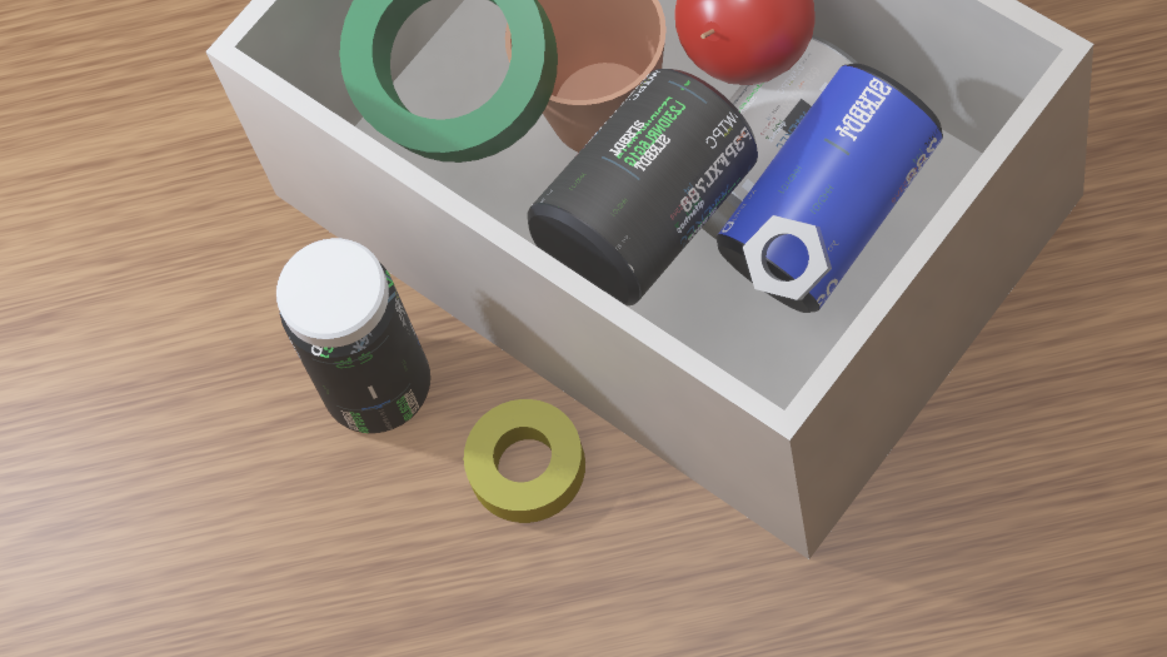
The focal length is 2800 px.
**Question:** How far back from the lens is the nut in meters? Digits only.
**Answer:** 1.42

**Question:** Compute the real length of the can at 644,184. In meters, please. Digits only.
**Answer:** 0.12

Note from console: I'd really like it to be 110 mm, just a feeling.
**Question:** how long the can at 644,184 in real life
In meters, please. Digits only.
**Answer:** 0.12

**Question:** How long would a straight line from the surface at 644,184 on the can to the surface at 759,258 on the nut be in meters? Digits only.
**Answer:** 0.07

